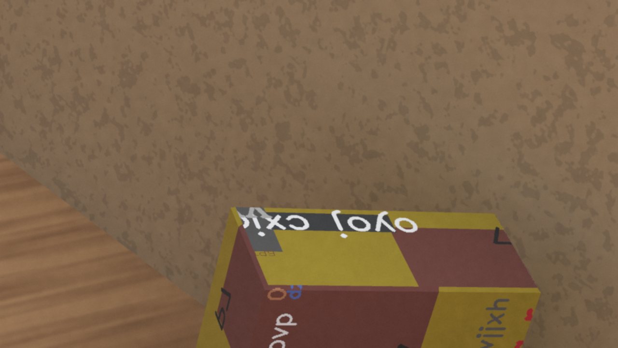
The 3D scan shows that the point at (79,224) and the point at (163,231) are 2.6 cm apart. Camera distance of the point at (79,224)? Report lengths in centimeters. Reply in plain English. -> The distance from the camera to the point at (79,224) is 50.2 cm.
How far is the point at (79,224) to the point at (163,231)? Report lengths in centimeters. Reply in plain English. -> The Euclidean distance from the point at (79,224) to the point at (163,231) measures 2.6 cm.
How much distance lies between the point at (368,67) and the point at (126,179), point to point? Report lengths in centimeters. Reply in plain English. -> A string stretched from the point at (368,67) to the point at (126,179) would measure 8.6 cm.
